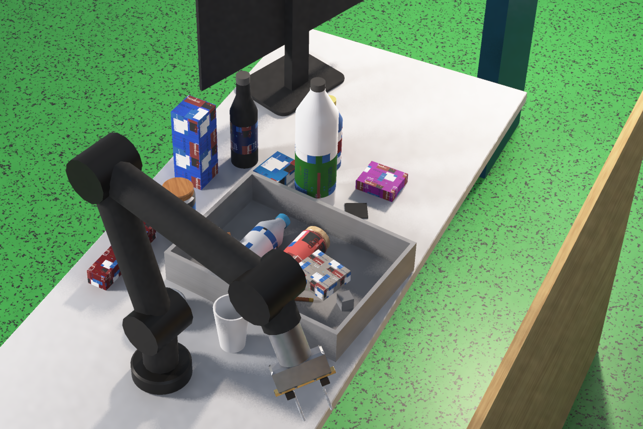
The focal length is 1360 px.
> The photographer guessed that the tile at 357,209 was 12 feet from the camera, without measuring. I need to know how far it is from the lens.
approx. 9.4 feet
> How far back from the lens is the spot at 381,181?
approx. 9.6 feet
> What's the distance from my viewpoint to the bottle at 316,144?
approx. 9 feet
